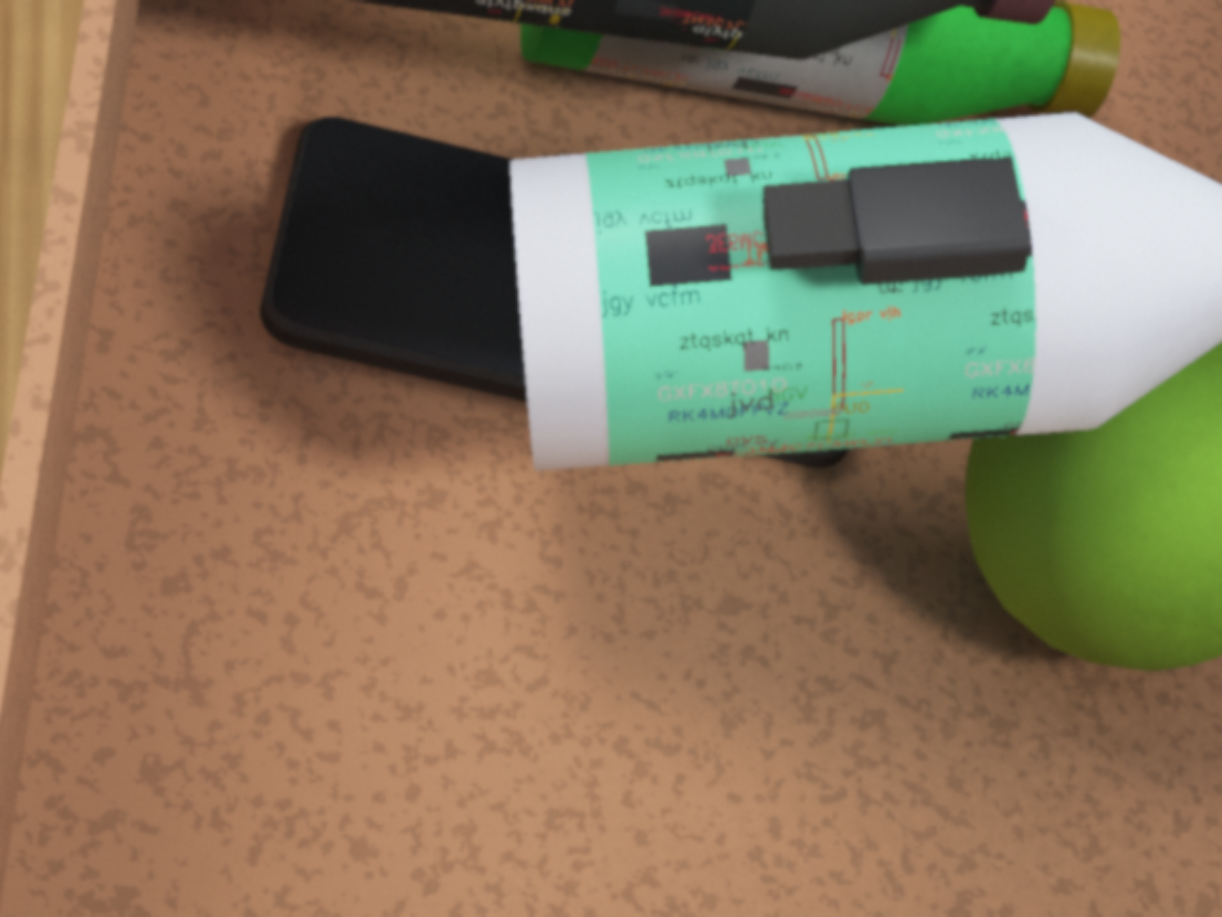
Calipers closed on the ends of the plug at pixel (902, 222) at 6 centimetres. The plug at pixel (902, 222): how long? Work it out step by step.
Physical size ≈ 6.0 cm, as given
Answer: 6.0 cm
